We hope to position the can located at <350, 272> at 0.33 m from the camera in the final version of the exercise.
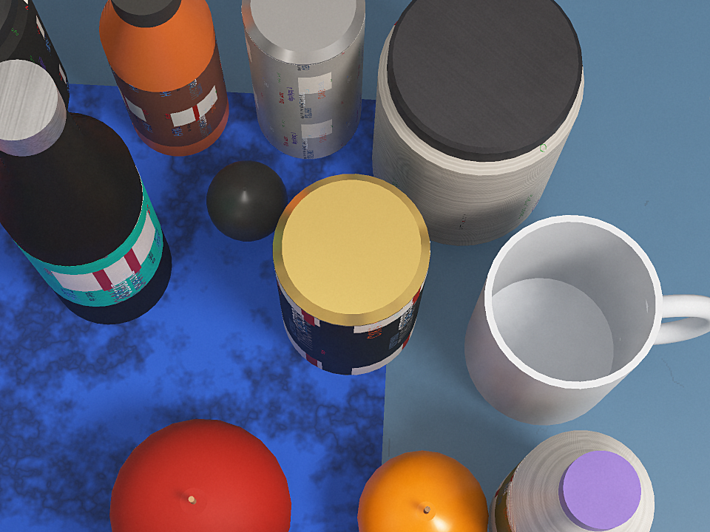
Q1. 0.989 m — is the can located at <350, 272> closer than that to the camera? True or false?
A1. true

